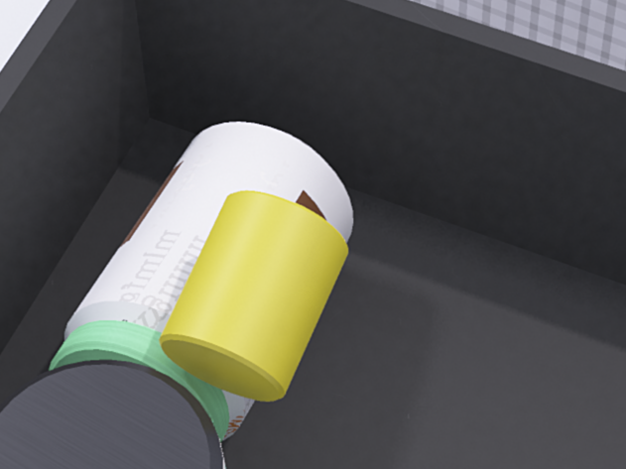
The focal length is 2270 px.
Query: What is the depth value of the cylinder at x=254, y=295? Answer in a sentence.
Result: The cylinder at x=254, y=295 sits about 76.1 centimeters away.
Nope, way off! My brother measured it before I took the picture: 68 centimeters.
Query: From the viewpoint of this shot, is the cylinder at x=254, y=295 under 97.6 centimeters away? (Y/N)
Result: Y
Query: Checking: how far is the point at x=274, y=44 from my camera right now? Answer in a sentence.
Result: The camera is 79.3 centimeters from the point at x=274, y=44.
